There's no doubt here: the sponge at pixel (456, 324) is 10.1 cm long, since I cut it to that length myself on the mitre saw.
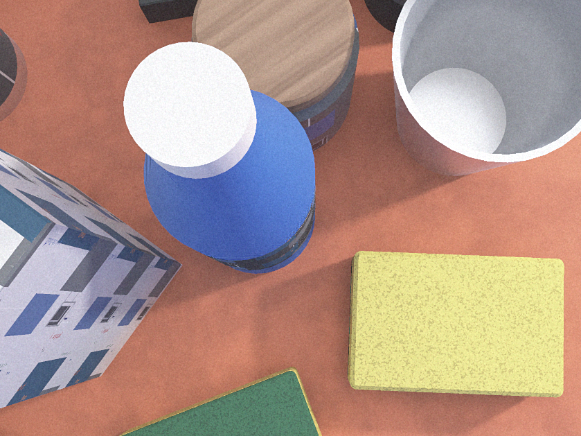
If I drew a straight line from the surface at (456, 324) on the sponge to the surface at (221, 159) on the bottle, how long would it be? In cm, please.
22 cm
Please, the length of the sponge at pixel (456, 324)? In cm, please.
It's 10.1 cm.
